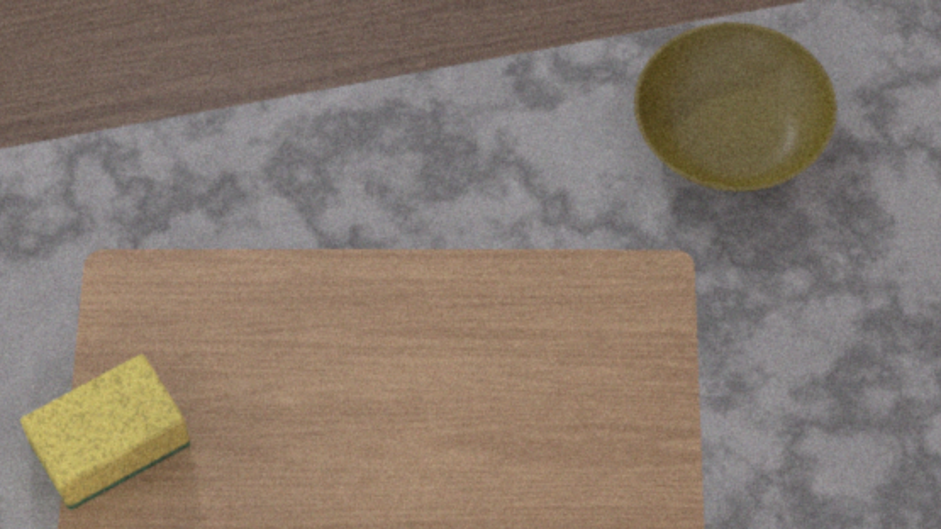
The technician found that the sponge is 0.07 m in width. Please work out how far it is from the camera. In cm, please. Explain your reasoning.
Actual size ≈ 7.0 cm (given)
Edges: (43, 465), (169, 396)
Size in the image = √((169 − 43)² + (465 − 396)²) = 144 px
Focal length ≈ 2400 px
Distance = focal length × actual size / size in the image = 2400 × 7.0 / 144 = 116.7 cm
